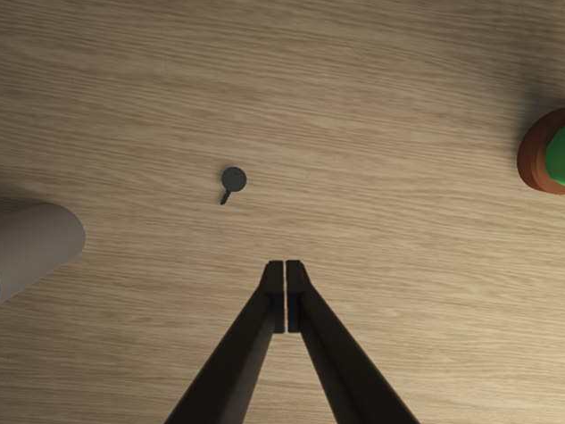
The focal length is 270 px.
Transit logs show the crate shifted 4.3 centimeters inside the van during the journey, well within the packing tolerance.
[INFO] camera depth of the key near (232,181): 28.7 centimeters.
